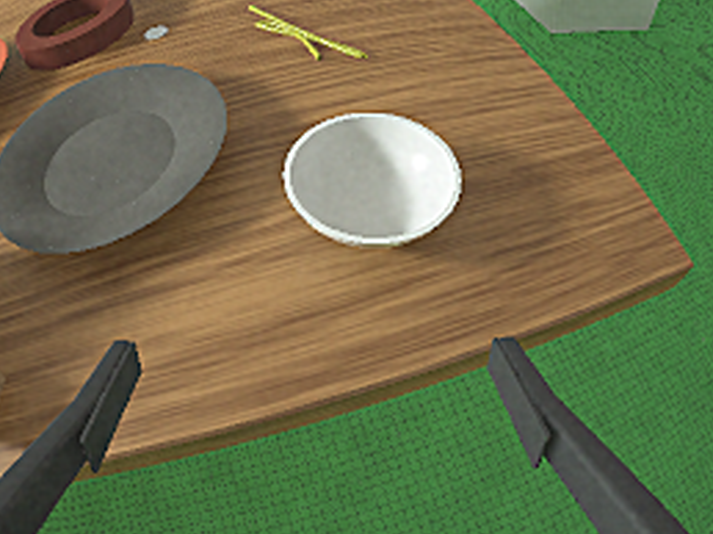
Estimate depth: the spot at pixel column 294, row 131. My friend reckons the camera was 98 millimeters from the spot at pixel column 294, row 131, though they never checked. 293 millimeters
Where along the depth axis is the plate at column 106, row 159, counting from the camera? 277 millimeters
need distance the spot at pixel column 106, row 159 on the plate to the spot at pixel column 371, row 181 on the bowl 164 millimeters
